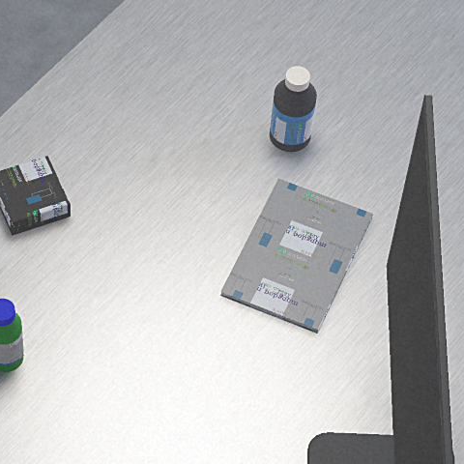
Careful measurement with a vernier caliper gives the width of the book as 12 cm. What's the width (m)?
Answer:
0.12 meters
